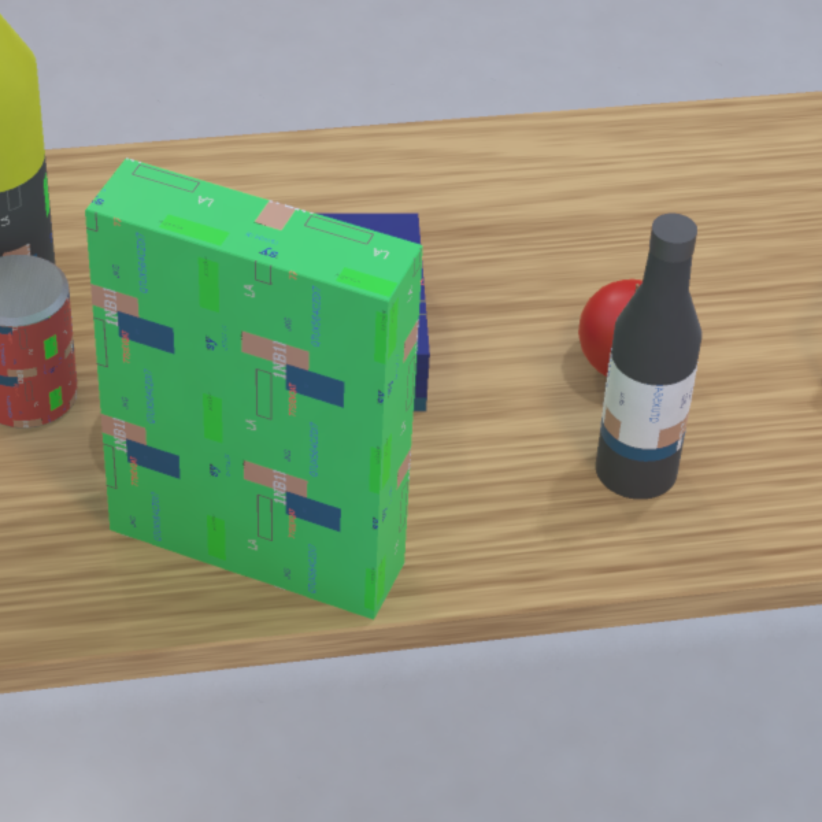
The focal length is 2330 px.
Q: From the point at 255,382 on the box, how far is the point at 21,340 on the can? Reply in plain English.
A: 0.8 ft or so.
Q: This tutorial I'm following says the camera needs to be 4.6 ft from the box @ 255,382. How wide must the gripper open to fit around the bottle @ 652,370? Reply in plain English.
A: It measures about 0.2 ft.
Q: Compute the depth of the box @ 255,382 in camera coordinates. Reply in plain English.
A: 4.8 ft, roughly.
